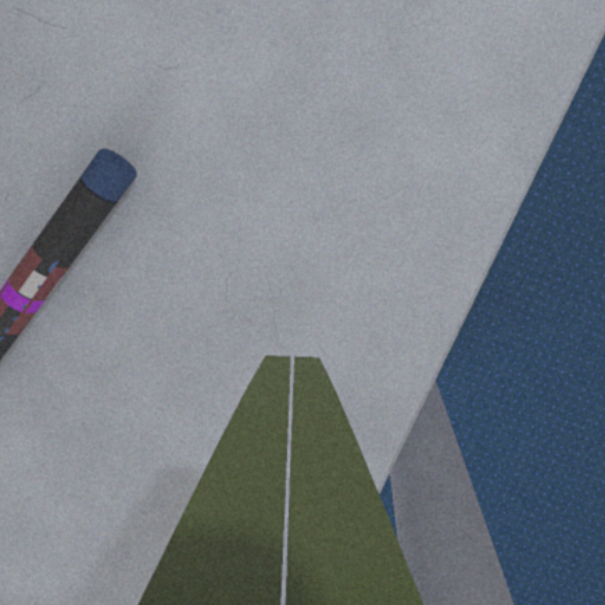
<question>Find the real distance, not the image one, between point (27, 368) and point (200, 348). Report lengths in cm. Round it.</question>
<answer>~8 centimetres</answer>
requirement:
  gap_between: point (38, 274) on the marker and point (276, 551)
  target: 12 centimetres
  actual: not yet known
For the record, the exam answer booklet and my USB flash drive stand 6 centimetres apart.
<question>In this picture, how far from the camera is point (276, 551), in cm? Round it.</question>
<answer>~8 centimetres</answer>
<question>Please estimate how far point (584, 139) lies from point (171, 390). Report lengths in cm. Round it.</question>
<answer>~90 centimetres</answer>
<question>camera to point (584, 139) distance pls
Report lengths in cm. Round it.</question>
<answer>~92 centimetres</answer>
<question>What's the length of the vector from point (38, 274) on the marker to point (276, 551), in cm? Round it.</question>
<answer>~18 centimetres</answer>
